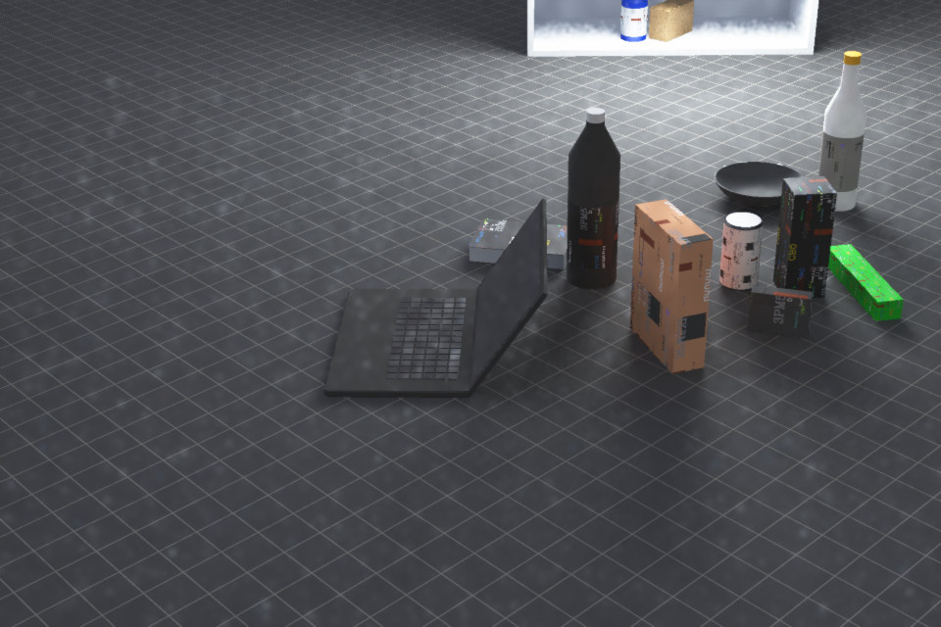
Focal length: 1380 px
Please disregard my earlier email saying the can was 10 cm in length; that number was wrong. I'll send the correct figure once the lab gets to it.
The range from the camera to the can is 234 cm.
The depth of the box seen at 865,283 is 232 cm.
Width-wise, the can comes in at 6 cm.
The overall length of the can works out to 13 cm.
